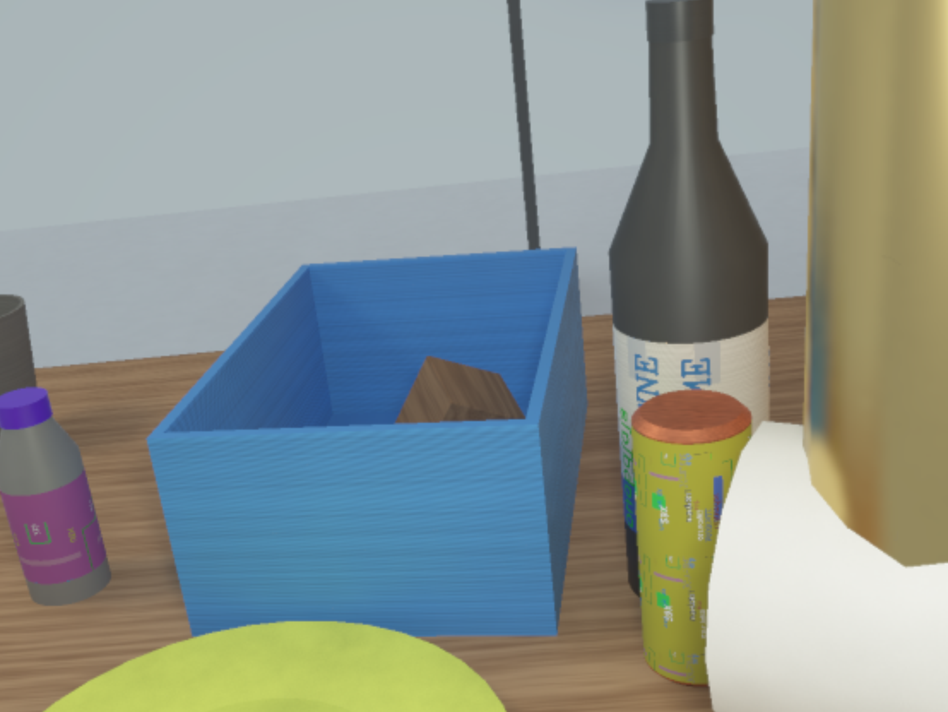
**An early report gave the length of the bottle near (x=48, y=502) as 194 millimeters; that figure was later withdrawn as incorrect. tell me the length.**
129 millimeters.

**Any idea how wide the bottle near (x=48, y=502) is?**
48 millimeters.

